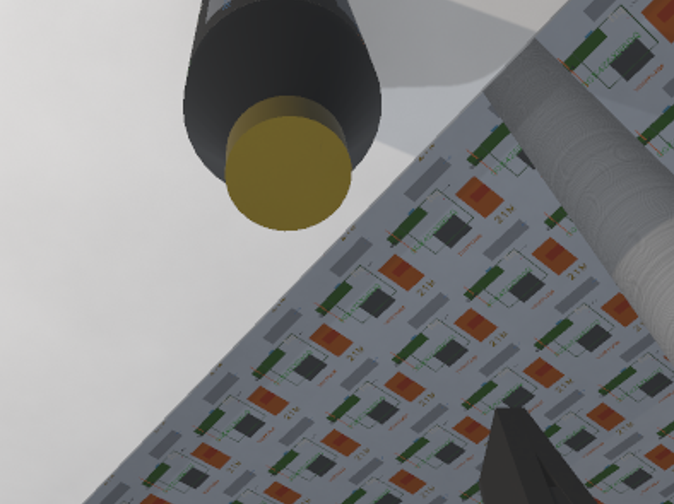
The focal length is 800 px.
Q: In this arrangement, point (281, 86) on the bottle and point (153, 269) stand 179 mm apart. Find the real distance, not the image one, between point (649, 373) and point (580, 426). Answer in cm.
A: roughly 17.7 cm
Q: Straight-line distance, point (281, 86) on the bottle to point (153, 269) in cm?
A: 17.9 cm
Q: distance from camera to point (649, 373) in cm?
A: roughly 163.3 cm
